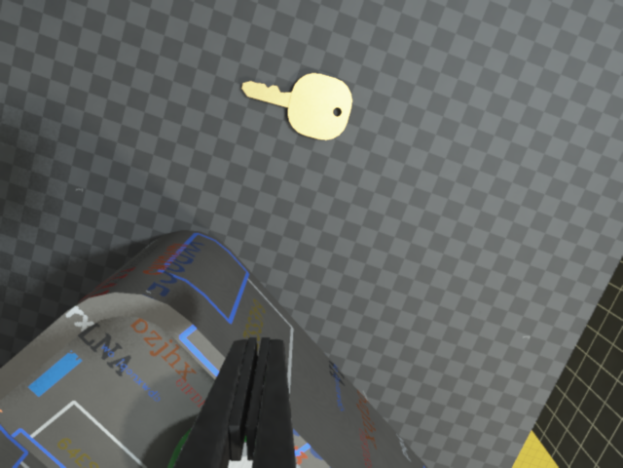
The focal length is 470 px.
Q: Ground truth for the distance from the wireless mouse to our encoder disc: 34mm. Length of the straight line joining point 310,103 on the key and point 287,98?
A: A straight line from point 310,103 on the key to point 287,98 would be 10mm long.
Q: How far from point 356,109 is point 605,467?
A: Measured point to point, point 605,467 and point 356,109 are 640mm apart.
